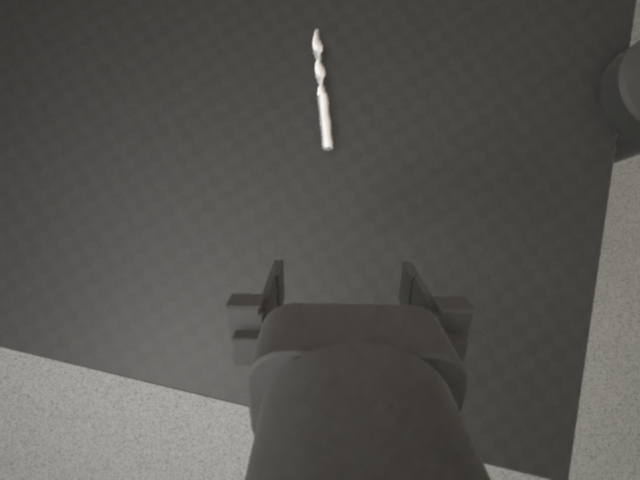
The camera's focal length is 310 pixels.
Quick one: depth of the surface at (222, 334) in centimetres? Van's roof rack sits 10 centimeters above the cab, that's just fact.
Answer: about 25.9 cm
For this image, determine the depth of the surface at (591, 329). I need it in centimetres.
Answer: about 83.7 cm
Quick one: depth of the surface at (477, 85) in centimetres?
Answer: about 27.4 cm
